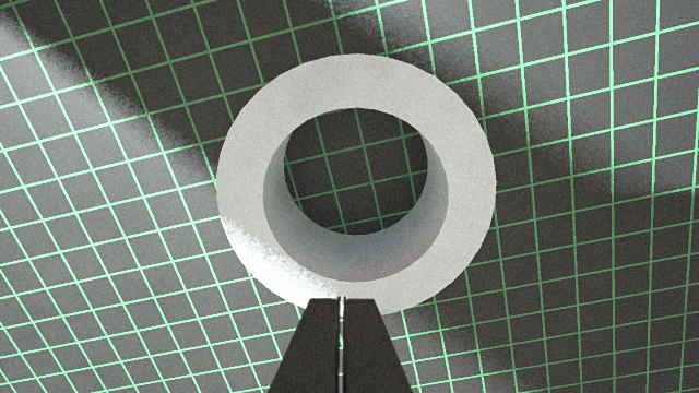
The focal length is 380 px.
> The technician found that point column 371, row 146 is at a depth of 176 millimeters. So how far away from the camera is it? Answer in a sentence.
The stated value is 176 millimeters.
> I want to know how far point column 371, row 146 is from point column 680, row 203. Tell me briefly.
151 millimeters
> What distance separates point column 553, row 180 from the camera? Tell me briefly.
180 millimeters from the camera.
